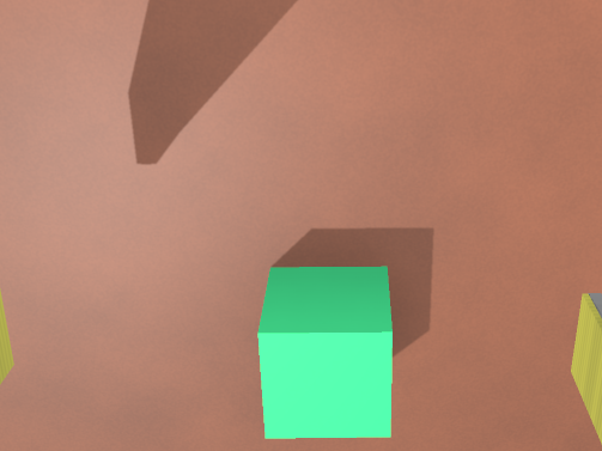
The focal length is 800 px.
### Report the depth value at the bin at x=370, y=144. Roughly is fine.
That's 18cm.

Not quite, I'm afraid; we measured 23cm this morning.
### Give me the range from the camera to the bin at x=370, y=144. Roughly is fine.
The camera is 23cm from the bin at x=370, y=144.

